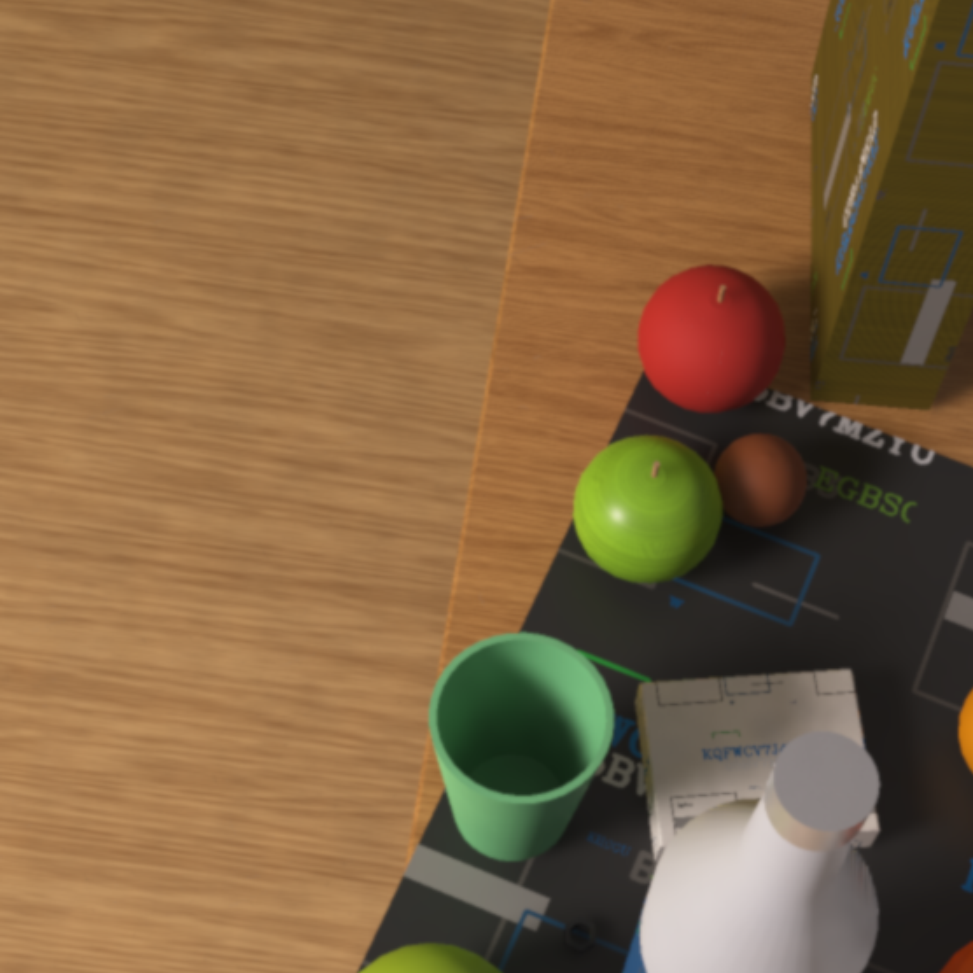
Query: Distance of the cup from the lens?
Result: Around 87 cm
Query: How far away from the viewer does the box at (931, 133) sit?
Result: Around 80 cm
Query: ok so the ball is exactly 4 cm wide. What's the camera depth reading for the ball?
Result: Around 92 cm
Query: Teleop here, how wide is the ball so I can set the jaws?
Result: 4 cm
